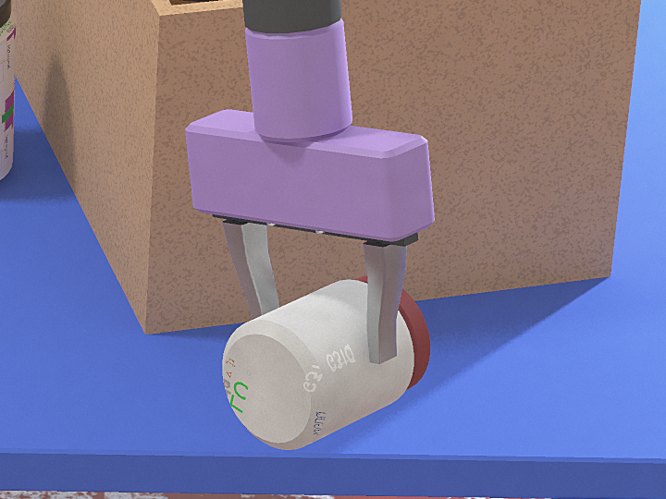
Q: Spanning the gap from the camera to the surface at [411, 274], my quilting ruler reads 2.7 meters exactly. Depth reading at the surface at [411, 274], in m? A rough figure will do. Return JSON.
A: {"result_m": 2.7}
